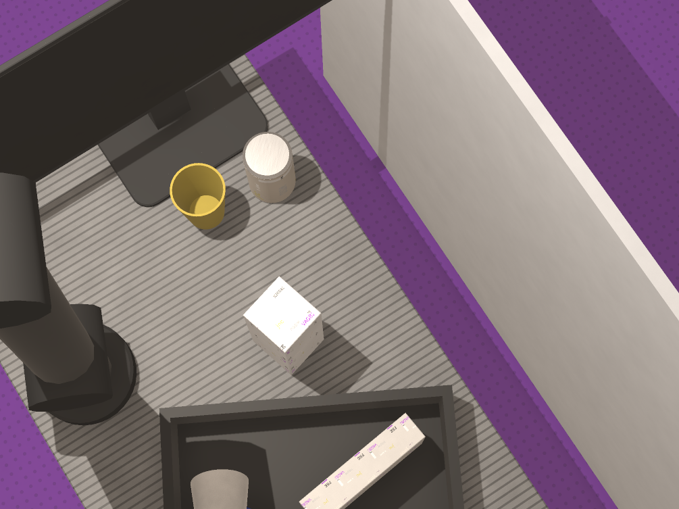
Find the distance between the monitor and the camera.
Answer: 1.65 m.
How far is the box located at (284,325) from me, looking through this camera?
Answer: 1.62 m.
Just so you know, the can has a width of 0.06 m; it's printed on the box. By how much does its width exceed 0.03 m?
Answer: 0.03 m.
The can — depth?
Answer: 1.62 m.
